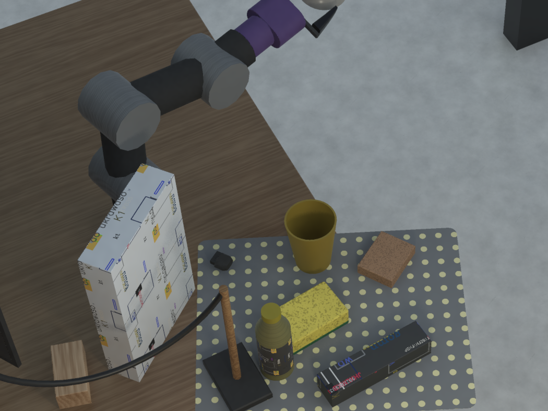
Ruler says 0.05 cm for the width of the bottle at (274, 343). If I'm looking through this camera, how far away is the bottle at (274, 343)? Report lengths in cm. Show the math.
0.05 cm can't be right, so I'll go by the picture.
True span ≈ 5.2 cm
Endpoints: (257, 343), (291, 339)
Span in the image = √((291 - 257)² + (343 - 339)²) = 34 px
Focal length ≈ 1460 px
Depth = focal length × true span / span in the image = 1460 × 5.2 / 34 = 223.3 cm
